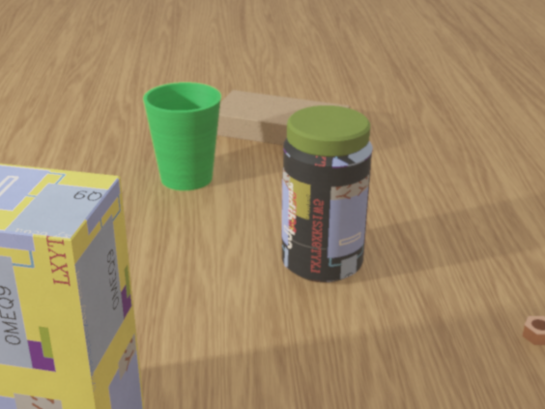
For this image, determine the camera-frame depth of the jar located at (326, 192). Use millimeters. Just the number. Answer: 556
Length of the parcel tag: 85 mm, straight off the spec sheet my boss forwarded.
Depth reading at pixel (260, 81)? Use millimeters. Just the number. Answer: 959
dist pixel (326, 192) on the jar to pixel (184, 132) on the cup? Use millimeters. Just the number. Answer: 182
